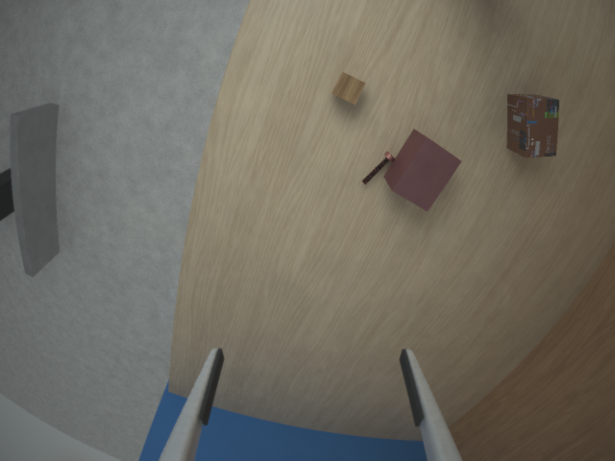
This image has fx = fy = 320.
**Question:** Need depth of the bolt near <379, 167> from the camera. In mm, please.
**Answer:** 403 mm, roughly.

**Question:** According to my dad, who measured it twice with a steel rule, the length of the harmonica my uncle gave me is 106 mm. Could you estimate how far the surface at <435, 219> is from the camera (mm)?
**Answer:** That's 446 mm.

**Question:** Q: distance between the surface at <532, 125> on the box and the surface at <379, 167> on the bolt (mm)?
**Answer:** It's about 216 mm.

